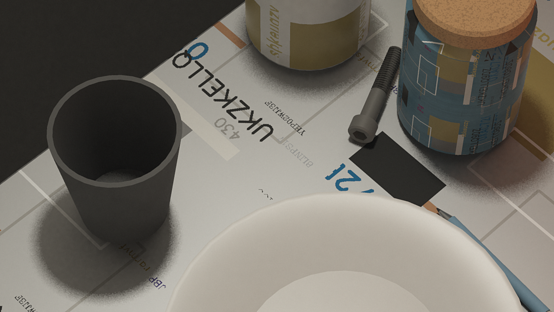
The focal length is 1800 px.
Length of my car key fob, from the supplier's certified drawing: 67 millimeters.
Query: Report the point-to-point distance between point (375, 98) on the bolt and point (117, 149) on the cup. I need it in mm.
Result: roughly 151 millimeters
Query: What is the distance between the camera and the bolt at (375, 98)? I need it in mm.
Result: Around 1035 millimeters.
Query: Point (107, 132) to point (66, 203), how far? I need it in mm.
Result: Estimated: 49 millimeters.
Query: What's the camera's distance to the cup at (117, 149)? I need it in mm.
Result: Roughly 1007 millimeters.
